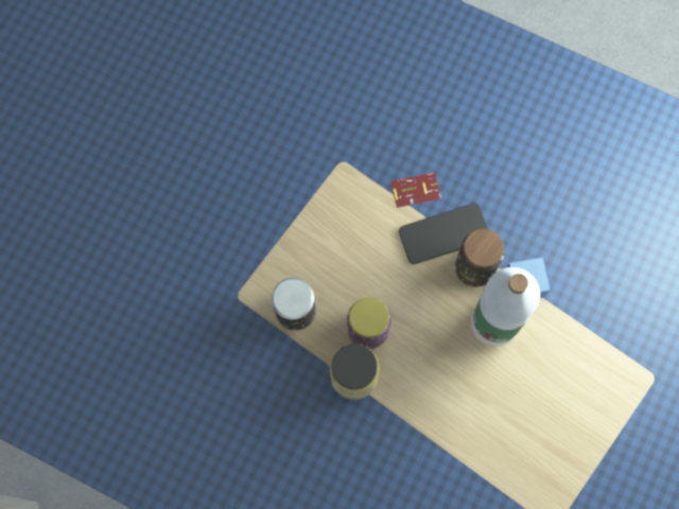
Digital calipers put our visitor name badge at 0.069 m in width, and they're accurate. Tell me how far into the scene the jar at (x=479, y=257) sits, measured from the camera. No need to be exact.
approx. 2 m
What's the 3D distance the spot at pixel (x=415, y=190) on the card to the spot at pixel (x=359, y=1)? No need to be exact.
approx. 0.4 m
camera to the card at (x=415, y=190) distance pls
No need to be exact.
approx. 2.1 m
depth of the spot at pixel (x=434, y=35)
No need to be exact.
approx. 2.2 m
